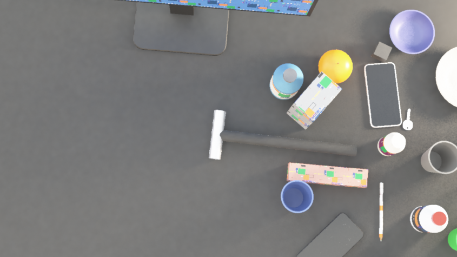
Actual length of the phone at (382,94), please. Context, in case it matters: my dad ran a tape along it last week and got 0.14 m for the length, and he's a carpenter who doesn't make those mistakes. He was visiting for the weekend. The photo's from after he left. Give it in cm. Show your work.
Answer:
Real size ≈ 14.0 cm (your figure)
Answer: 14.0 cm
